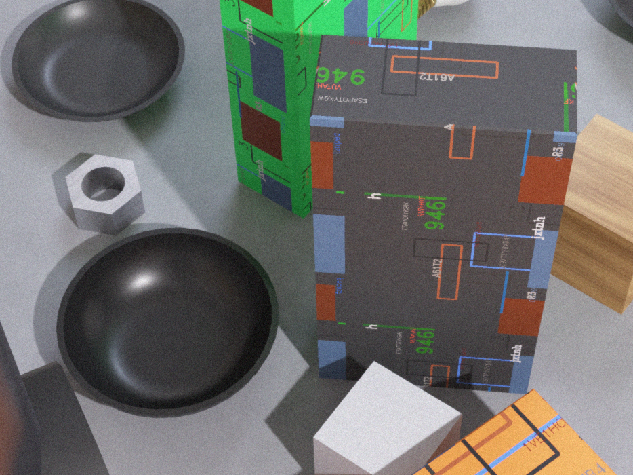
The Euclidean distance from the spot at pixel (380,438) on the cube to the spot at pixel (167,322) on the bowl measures 12.6 cm.
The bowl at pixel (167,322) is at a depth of 63.4 cm.
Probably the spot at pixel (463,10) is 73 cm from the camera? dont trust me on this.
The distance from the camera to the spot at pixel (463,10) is 74.9 cm.
